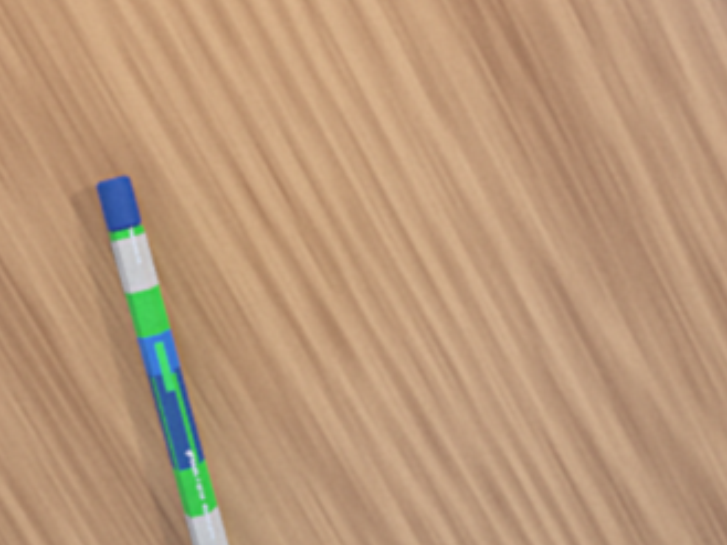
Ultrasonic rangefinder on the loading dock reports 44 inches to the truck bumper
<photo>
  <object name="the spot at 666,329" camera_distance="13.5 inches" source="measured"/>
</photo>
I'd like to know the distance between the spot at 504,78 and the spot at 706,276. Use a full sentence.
The distance from the spot at 504,78 to the spot at 706,276 is 4.4 inches.
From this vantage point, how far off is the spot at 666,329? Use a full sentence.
The depth of the spot at 666,329 is 13.5 inches.
